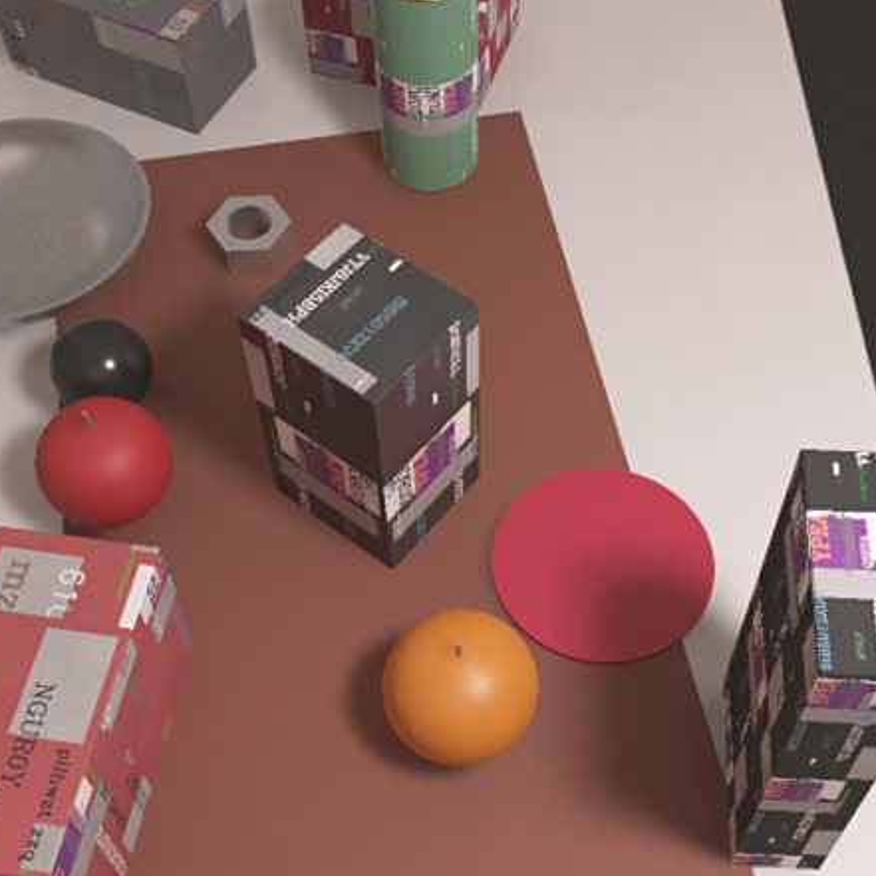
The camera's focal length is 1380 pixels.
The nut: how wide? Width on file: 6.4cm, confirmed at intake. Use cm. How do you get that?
Real span ≈ 6.4 cm (given)
So the width is 6.4 cm.
